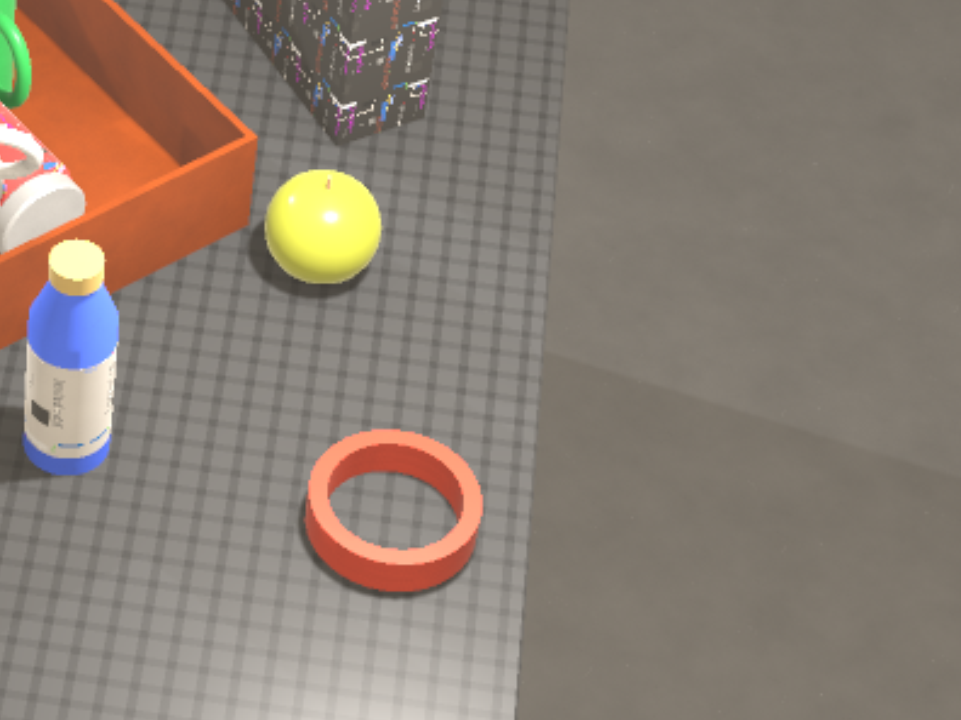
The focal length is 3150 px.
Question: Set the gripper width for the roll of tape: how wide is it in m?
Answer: Approximately 0.09 m.

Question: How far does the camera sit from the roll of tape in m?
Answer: Approximately 1.71 m.

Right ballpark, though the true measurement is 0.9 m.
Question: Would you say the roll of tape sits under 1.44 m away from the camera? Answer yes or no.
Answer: Yes.

